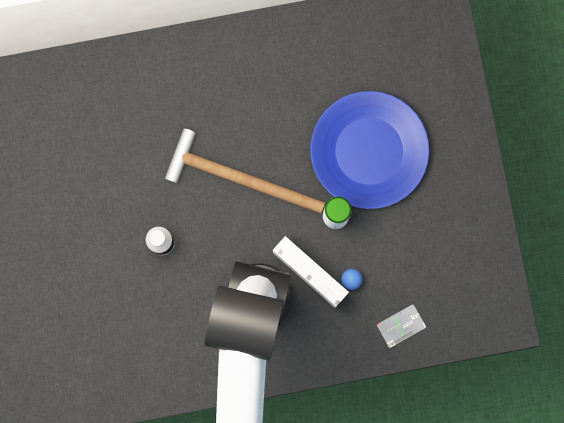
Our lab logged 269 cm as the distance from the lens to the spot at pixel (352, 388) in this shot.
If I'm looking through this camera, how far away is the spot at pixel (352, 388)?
269 cm
